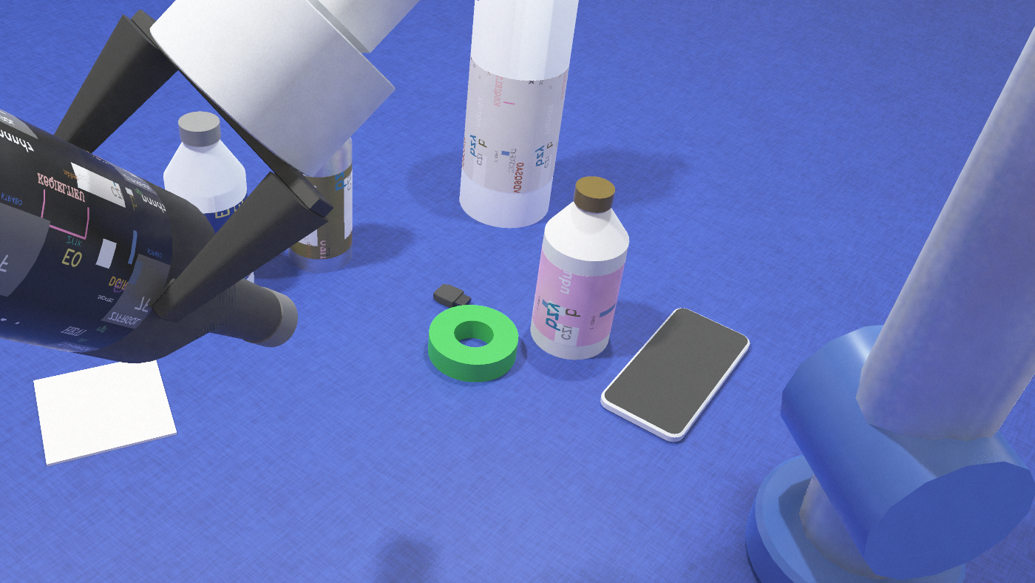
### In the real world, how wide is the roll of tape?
Probably around 7 cm.

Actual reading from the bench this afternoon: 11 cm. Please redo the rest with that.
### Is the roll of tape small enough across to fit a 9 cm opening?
Nope.

